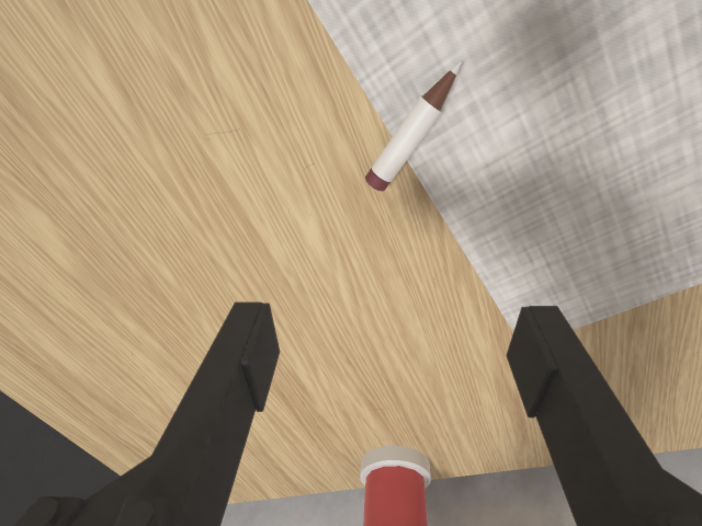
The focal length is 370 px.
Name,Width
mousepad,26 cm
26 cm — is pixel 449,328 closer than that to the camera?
No
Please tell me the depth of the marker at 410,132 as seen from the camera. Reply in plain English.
It's about 23 cm away.
